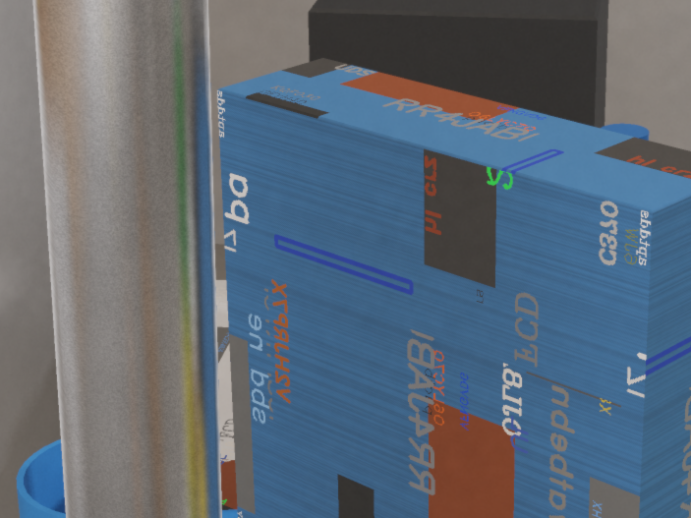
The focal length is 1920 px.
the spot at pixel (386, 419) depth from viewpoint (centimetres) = 70.3
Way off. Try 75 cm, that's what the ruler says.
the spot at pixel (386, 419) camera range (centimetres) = 75
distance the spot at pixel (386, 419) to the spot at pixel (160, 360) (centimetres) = 21.5
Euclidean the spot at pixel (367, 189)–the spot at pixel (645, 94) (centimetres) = 281.5
